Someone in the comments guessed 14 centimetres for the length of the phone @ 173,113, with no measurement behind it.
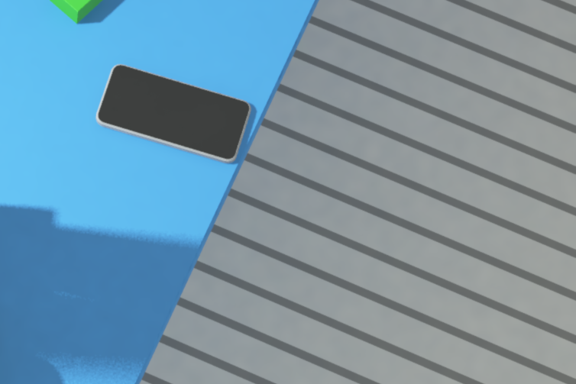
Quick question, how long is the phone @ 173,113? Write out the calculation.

Distance from the camera ≈ 292.1 cm
Opposite edges: (104, 92), (243, 134)
Apparent span = sqrt((243 - 104)^2 + (134 - 92)^2) = 145 px
Focal length ≈ 2740 px
Physical span = distance from the camera * apparent span / focal length = 292.1 * 145 / 2740 = 15.5 cm
